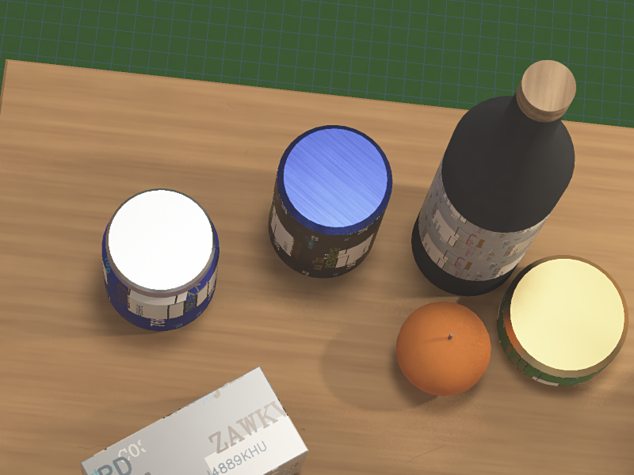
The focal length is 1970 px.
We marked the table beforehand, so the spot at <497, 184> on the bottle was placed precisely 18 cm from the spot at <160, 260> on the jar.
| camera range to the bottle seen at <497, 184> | 91 cm. |
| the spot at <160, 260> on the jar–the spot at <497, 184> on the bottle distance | 18 cm. |
